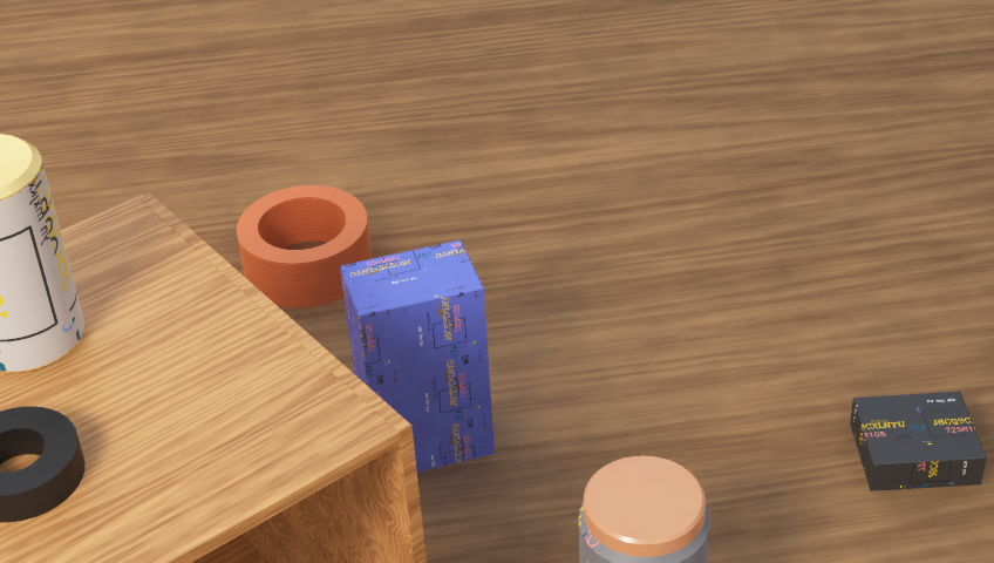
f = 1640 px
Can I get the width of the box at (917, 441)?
8.6 centimeters.
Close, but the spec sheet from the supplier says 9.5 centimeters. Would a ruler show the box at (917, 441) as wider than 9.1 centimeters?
Yes.
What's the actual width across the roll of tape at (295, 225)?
12 centimeters.
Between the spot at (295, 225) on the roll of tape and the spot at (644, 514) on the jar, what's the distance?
62.9 centimeters.
